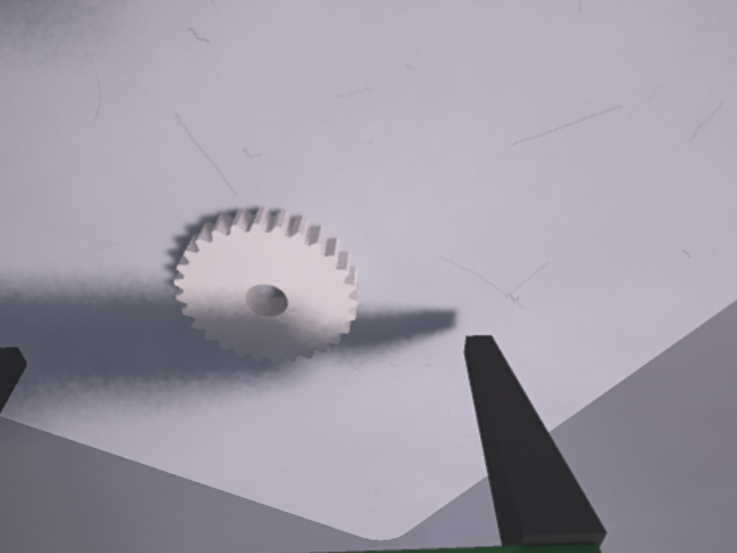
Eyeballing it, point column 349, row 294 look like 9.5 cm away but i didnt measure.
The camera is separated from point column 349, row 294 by 12.7 cm.
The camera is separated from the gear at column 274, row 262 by 12 cm.
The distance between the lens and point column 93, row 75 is 10.3 cm.
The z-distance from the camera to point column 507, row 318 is 13.8 cm.
